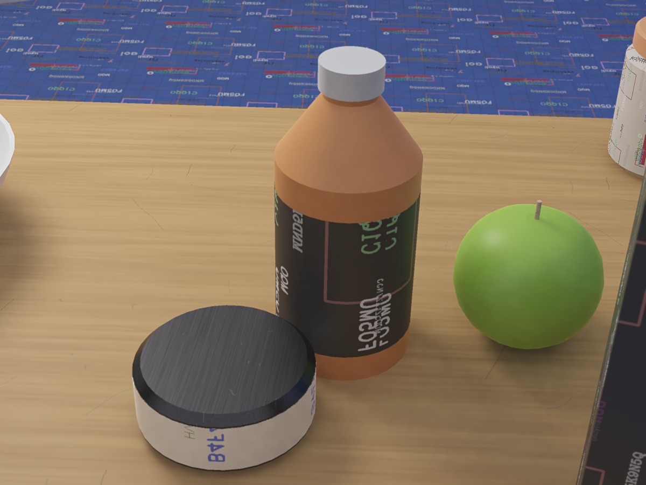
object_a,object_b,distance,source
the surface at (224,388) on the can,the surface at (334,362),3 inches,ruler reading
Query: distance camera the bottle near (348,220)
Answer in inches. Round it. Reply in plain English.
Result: It's 20 inches away.
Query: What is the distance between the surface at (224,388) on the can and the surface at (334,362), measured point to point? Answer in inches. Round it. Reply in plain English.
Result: Using the given value, 3 inches.
